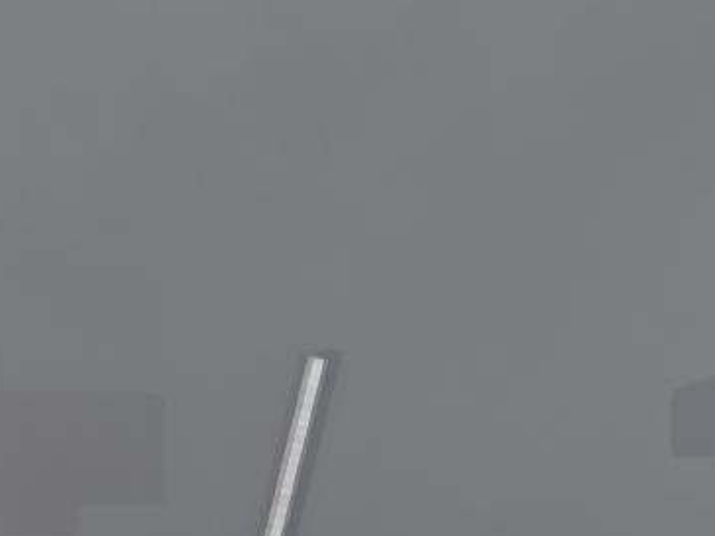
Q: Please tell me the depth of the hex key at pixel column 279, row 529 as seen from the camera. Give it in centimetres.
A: 17.2 cm
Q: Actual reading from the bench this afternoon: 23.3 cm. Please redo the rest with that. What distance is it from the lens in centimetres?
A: 23.3 cm
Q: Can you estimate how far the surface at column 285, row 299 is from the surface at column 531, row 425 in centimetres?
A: 6.1 cm
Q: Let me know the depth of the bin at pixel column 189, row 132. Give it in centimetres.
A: 22.9 cm
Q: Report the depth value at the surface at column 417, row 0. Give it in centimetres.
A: 23.2 cm
